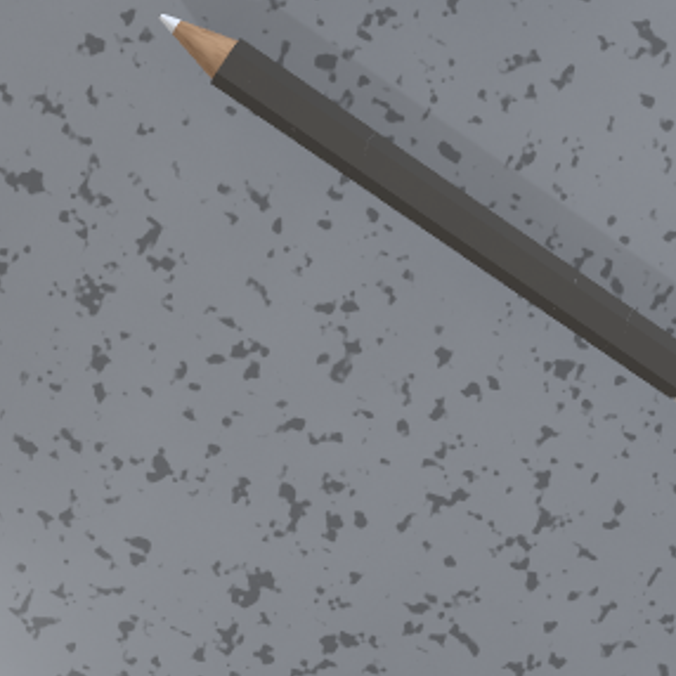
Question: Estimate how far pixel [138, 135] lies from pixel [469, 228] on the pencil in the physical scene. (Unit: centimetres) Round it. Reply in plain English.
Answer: Approximately 6 centimeters.

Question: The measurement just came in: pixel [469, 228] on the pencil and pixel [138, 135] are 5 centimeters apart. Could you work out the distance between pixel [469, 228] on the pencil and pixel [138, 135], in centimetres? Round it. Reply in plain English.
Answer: Straight line: 5 centimeters.

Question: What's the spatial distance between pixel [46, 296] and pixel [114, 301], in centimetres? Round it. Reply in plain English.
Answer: I get 1 centimeter.

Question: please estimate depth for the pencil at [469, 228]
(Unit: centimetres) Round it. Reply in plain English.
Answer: That's 16 centimeters.

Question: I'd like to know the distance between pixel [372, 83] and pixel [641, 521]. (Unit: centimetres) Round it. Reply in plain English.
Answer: It comes to 8 centimeters.

